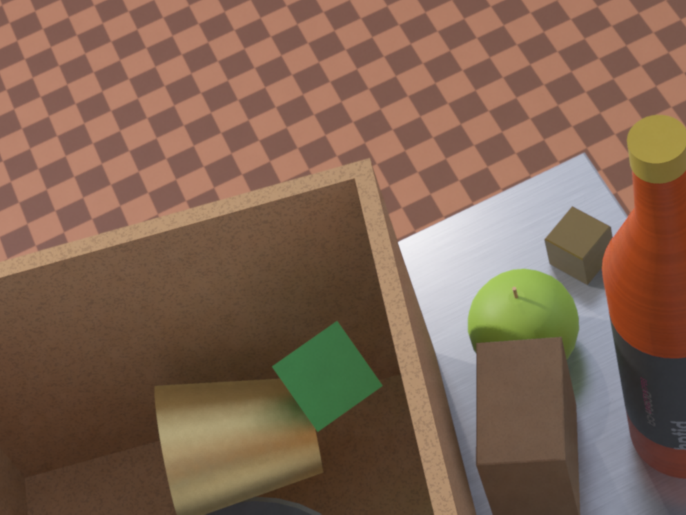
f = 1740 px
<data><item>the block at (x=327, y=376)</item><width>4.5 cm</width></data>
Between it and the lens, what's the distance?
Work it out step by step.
Physical size = 4.5 cm (given)
Opposite edges: (294, 399), (359, 353)
Apparent size = √((359 - 294)² + (399 - 353)²) = 80 px
Distance from the camera = focal length · physical size / apparent size = 1740 · 4.5 / 80 = 97.9 cm
